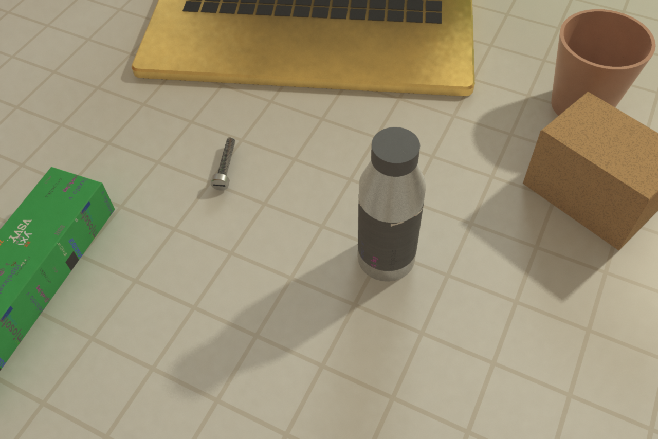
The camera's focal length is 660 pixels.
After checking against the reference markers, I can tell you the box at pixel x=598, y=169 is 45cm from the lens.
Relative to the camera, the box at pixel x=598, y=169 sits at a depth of 45cm.
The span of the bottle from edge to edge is 4cm.
